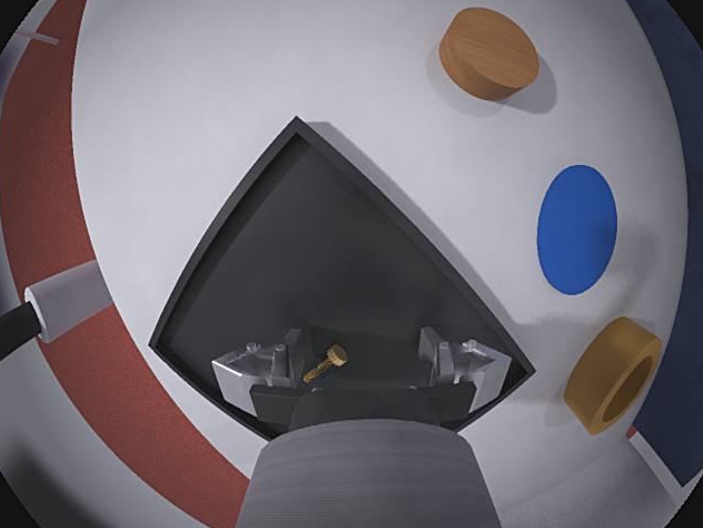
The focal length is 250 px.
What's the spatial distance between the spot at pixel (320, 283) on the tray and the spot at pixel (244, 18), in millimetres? 174
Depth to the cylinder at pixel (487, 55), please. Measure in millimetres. 80
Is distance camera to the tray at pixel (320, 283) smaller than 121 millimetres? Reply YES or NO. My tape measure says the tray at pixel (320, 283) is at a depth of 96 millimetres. YES
